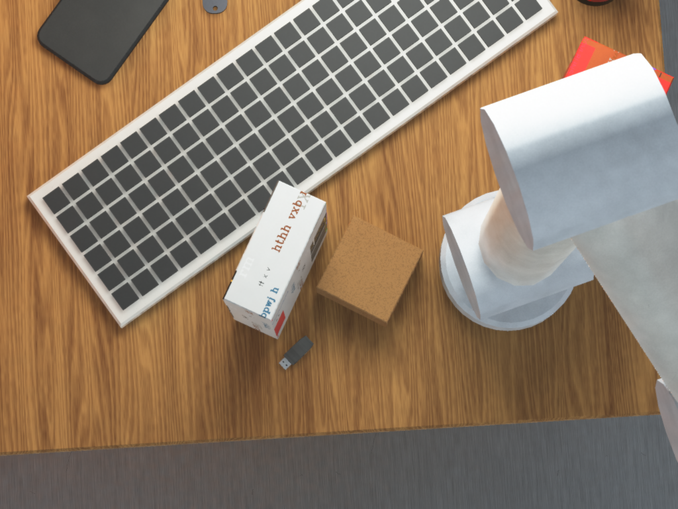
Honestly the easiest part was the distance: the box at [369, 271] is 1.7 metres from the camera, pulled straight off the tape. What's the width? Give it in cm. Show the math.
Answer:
Distance from the camera = 170.0 cm (as stated)
Edges: (333, 252), (404, 288)
Apparent span = √((404 - 333)² + (288 - 252)²) = 80 px
Focal length ≈ 2150 px
Physical span = distance from the camera × apparent span / focal length = 170.0 × 80 / 2150 = 6.3 cm
